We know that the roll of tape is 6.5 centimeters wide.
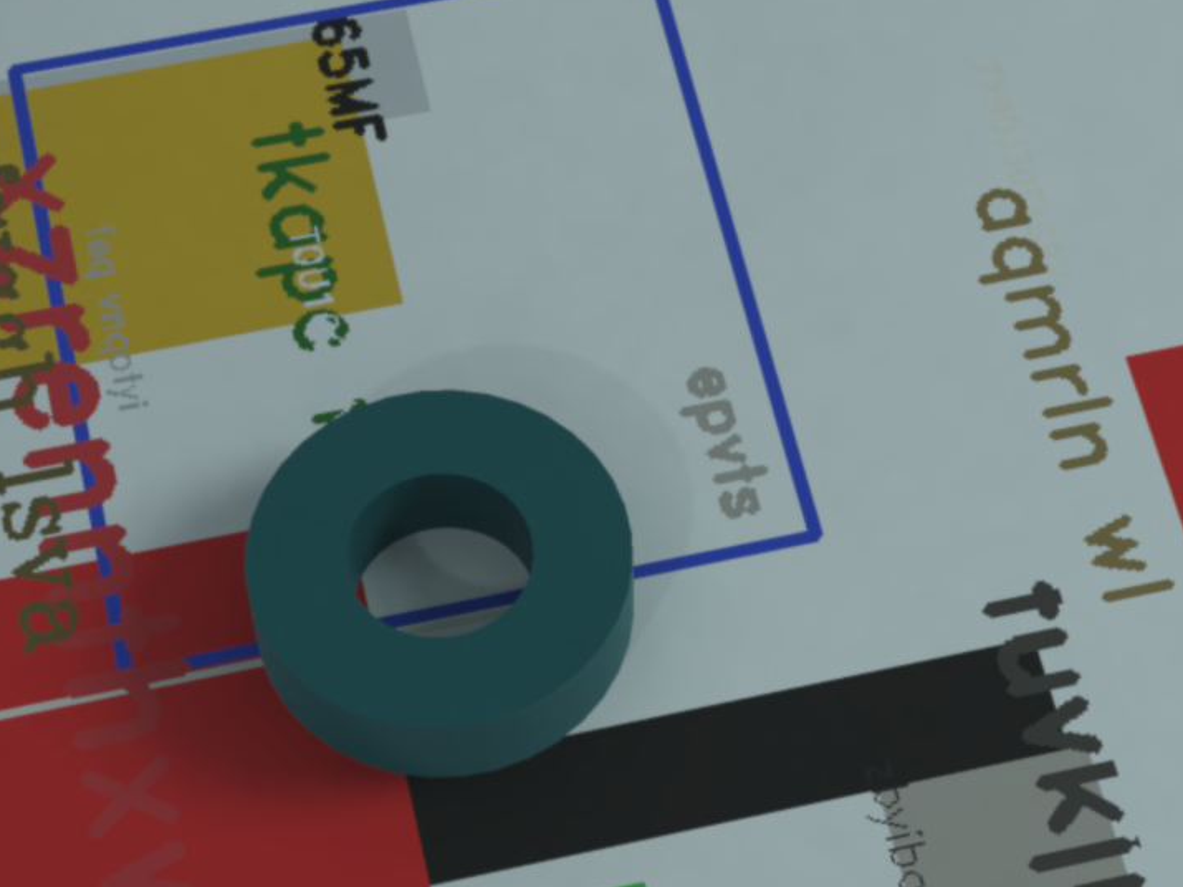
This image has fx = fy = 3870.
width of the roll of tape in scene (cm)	6.5
